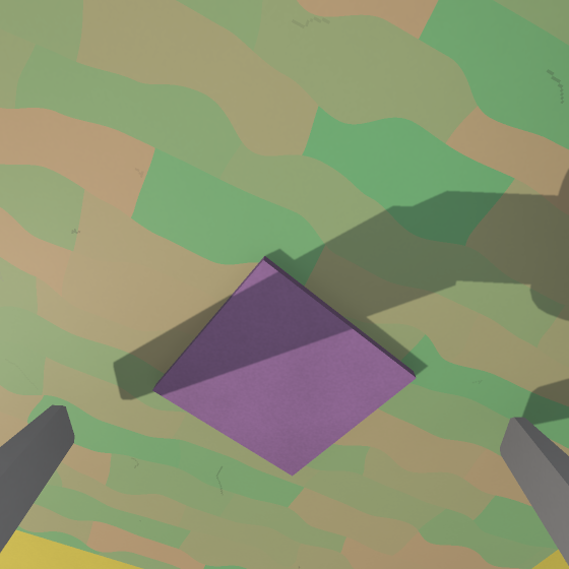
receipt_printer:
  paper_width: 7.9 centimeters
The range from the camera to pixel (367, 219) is 7.1 centimeters.
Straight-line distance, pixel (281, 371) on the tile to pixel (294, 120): 5.4 centimeters.
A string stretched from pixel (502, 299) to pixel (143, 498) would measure 11.6 centimeters.
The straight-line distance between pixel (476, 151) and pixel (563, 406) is 6.8 centimeters.
